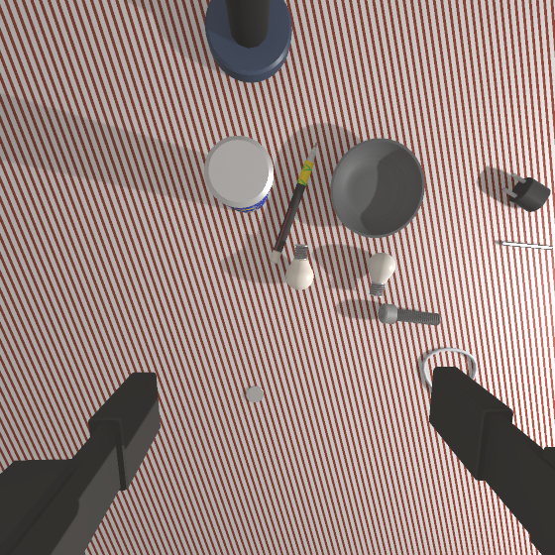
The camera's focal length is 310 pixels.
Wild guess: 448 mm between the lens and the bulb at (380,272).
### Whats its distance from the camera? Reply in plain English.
Approximately 360 mm.

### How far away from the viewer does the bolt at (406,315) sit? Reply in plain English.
About 383 mm.

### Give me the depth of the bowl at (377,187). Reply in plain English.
Close to 368 mm.

